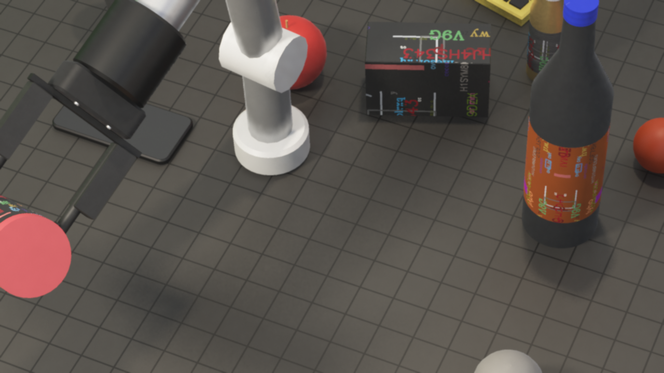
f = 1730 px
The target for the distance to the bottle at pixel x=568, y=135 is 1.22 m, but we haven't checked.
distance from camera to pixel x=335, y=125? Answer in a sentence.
In camera coordinates, pixel x=335, y=125 has a depth of 1.83 m.

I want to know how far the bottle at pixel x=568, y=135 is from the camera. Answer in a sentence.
The camera is separated from the bottle at pixel x=568, y=135 by 1.59 m.

